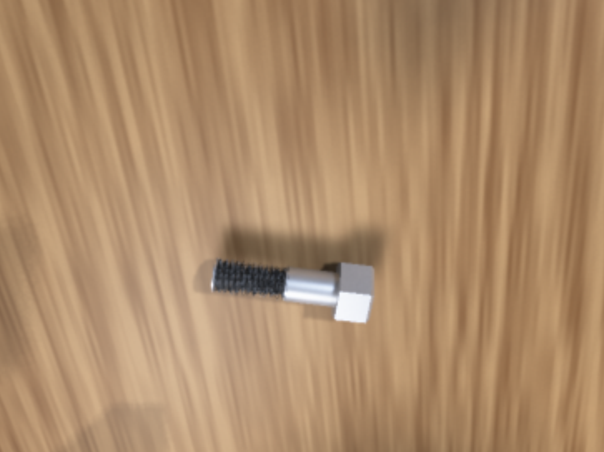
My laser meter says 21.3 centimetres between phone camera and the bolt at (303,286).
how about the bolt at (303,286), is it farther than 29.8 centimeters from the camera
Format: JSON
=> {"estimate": false}
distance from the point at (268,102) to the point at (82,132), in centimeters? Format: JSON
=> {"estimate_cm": 6.6}
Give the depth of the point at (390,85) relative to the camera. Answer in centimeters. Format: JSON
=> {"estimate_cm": 19.5}
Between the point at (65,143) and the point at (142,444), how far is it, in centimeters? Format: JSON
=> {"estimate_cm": 14.4}
